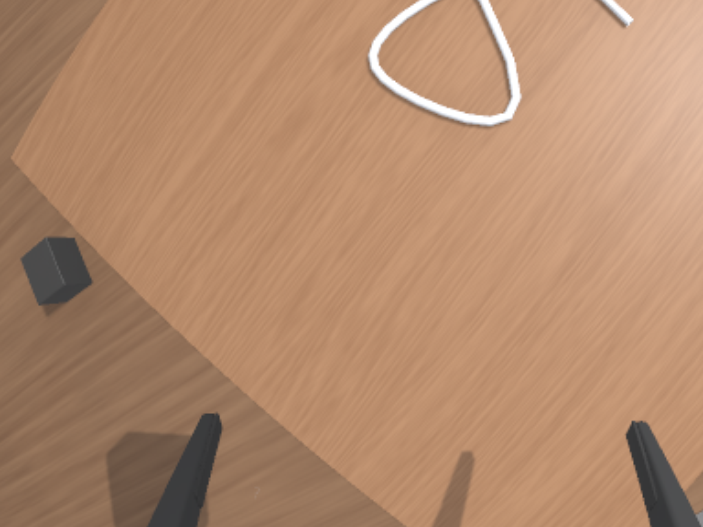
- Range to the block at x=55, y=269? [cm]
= 25.2
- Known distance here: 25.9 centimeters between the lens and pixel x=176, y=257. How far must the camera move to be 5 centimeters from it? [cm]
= 20.9
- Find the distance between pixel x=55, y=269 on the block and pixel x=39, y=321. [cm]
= 4.8
